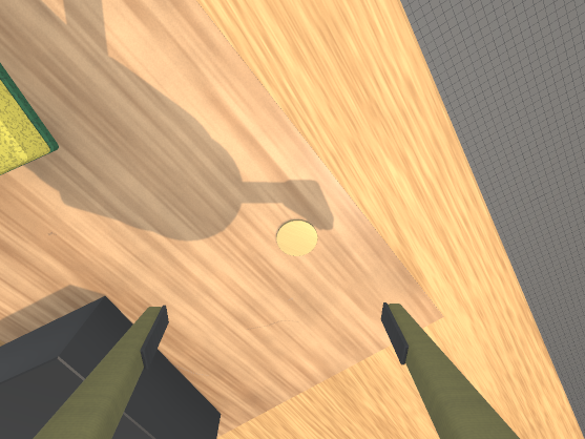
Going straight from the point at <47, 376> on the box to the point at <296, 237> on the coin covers 15.9 centimeters.
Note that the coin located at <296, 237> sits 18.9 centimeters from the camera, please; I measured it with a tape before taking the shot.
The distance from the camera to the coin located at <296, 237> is 18.9 centimeters.
